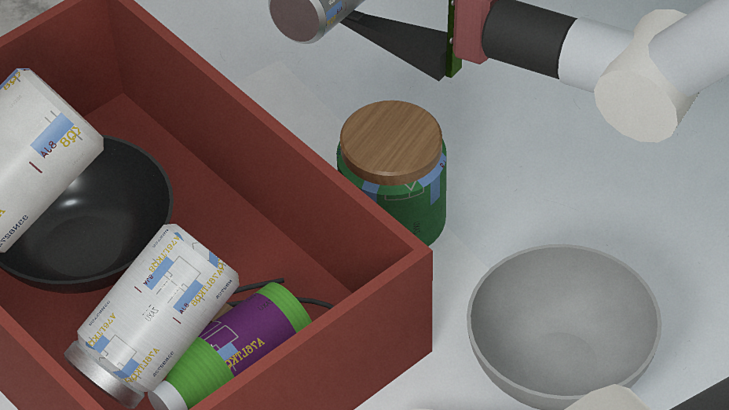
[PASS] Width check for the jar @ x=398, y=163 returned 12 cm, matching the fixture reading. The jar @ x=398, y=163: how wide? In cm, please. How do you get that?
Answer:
Real size ~ 12.0 cm (from the question)
So the width is 12.0 cm.
